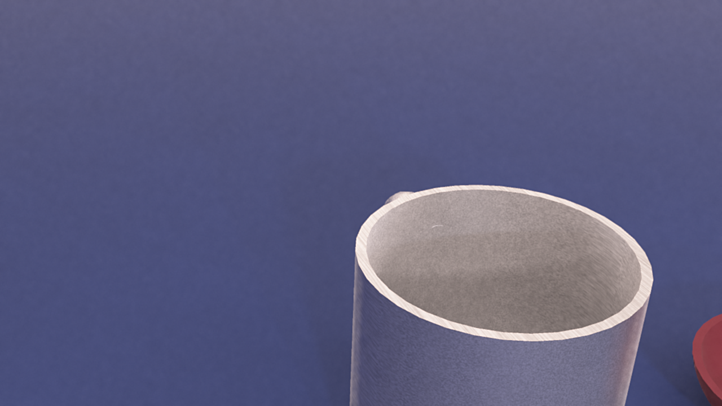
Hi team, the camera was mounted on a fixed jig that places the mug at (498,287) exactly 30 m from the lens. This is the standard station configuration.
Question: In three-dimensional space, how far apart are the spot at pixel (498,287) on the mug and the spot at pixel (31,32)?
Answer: 51 centimeters.

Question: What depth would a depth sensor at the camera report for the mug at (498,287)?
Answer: I think there's been a mix-up: it looks like 30 centimeters, not 30 m.

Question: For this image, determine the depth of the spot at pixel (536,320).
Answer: 30 centimeters.

